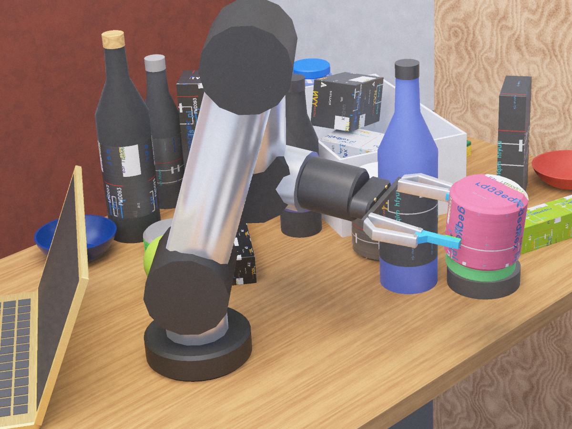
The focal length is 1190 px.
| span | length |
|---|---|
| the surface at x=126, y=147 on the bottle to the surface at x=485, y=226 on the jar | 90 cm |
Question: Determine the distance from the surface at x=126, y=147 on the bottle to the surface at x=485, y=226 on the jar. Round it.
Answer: 90 cm

